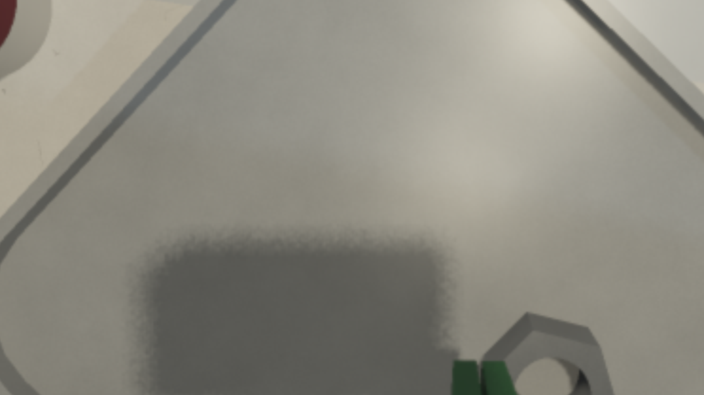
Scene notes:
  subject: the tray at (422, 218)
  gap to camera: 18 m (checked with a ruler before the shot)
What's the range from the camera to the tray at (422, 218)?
I think there's been a mix-up: it looks like 18.3 centimeters, not 18 m.

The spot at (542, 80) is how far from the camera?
17.2 centimeters.

